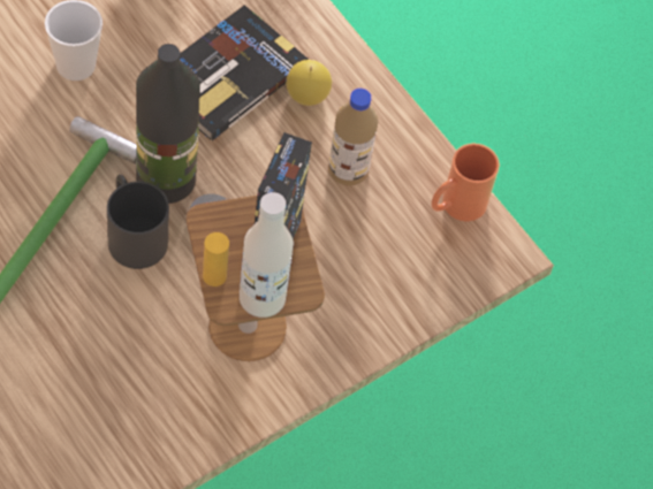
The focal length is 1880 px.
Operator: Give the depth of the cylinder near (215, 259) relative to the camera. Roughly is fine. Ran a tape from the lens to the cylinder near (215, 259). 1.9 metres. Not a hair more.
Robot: 1.9 metres.
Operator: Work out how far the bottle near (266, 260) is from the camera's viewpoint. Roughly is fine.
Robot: Around 1.8 metres.
